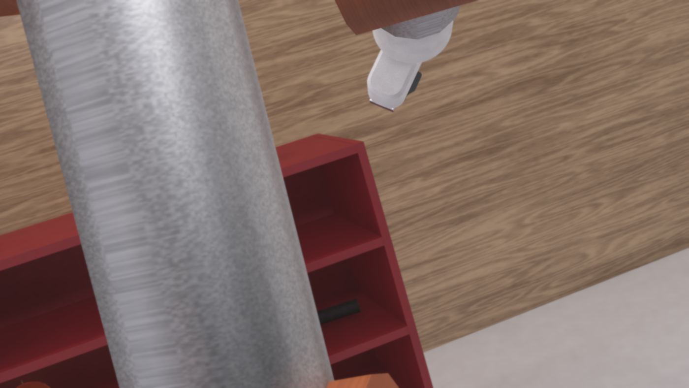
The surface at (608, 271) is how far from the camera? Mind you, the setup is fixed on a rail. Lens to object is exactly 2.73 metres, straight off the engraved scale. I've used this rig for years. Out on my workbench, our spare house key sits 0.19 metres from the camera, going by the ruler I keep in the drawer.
2.73 metres

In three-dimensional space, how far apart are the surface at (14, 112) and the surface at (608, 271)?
1.811 metres

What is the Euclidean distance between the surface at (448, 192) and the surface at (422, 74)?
0.356 metres

